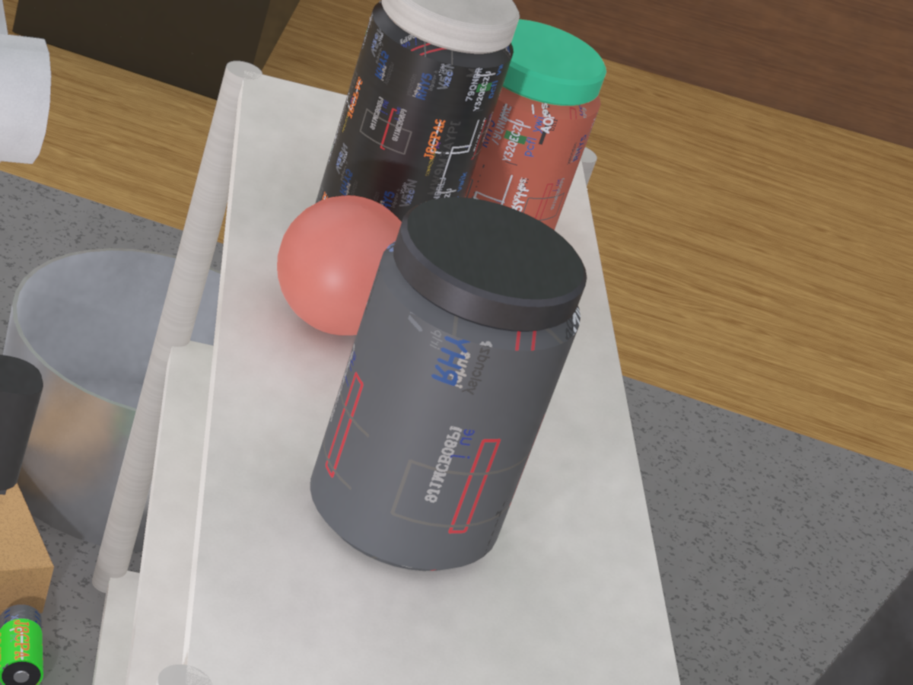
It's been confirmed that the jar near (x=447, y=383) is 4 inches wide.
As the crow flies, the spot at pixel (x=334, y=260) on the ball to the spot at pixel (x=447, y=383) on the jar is 8 inches.
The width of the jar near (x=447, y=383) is 4 inches.
